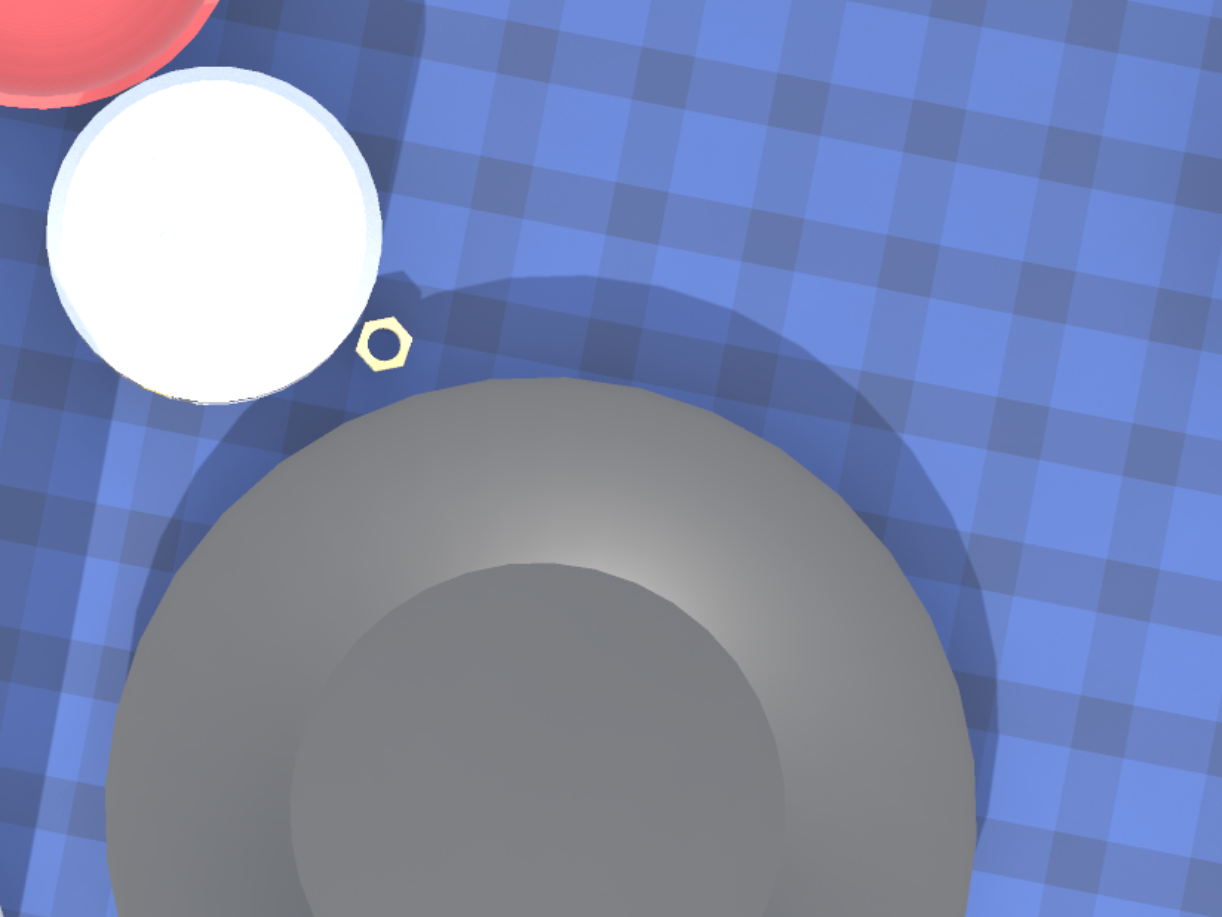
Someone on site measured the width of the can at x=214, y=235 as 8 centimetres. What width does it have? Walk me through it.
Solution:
Actual span = 8.0 cm (your figure)
No estimate is needed, so the answer is 8.0 cm.
